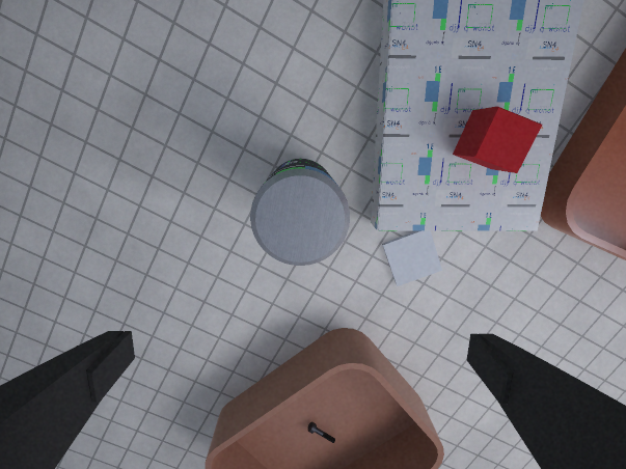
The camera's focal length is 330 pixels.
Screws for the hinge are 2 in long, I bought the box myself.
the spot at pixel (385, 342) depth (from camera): 15 in.
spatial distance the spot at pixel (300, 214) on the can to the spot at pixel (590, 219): 12.8 in.
